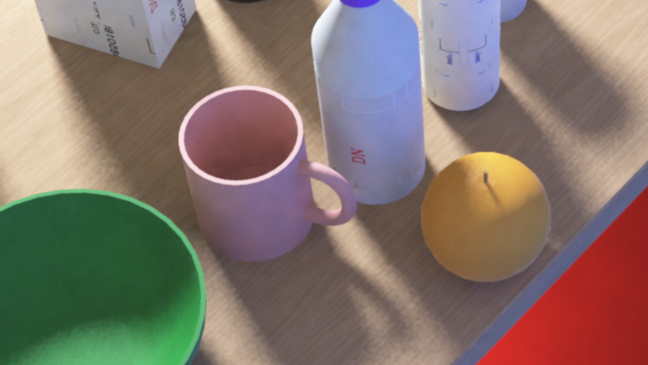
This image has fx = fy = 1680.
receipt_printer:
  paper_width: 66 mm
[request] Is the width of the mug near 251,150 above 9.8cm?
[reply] no
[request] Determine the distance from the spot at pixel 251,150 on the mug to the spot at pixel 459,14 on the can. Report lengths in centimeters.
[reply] about 16.6cm
